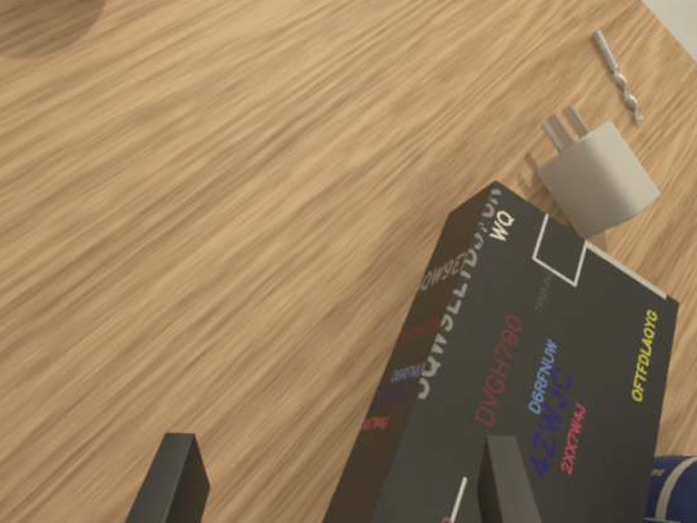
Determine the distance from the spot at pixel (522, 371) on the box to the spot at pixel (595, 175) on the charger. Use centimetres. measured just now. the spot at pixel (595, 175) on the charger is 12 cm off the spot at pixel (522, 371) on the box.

12 cm.

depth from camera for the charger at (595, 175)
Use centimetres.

Roughly 28.4 cm.

